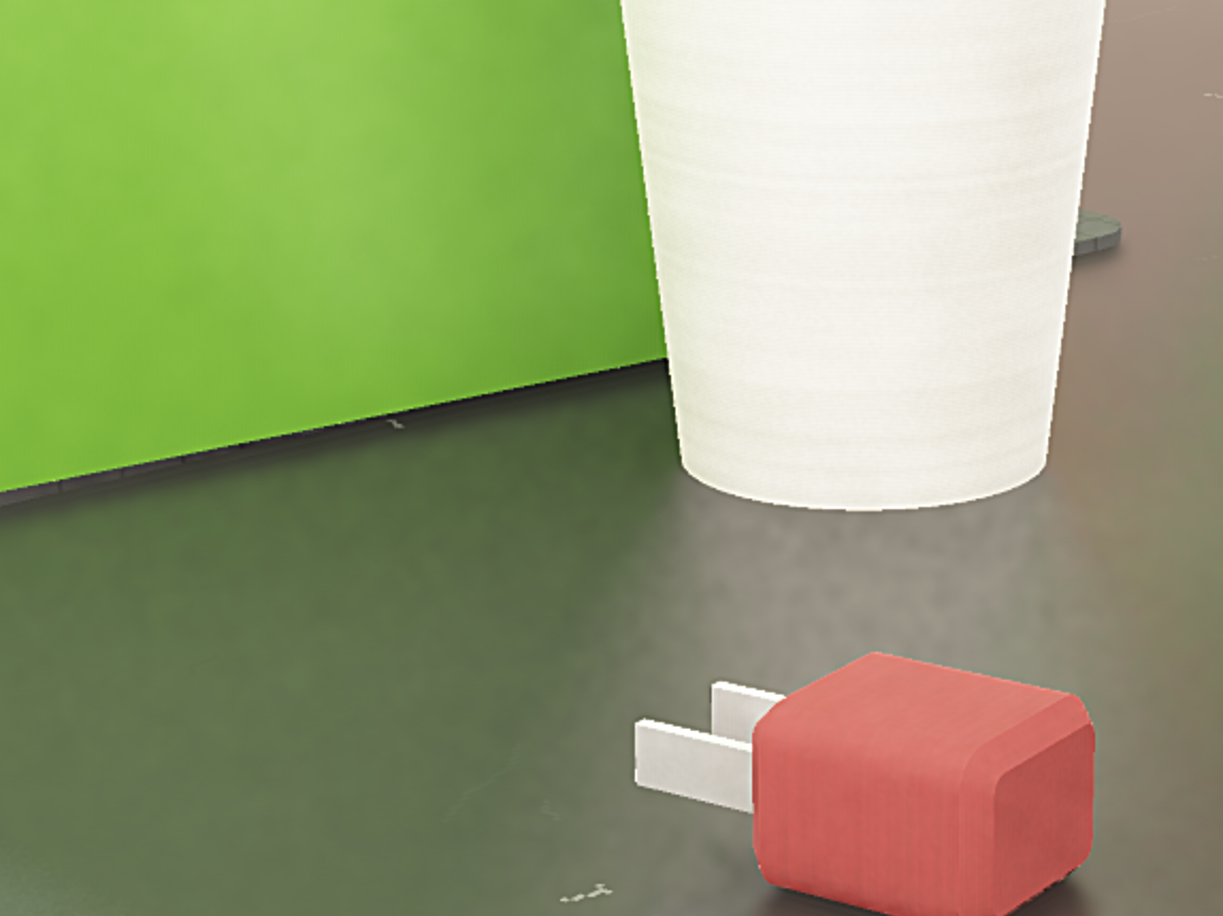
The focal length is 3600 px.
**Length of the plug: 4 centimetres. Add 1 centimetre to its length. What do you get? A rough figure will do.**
That comes to 5 centimetres.

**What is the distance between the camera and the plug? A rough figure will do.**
It's 29 centimetres away.

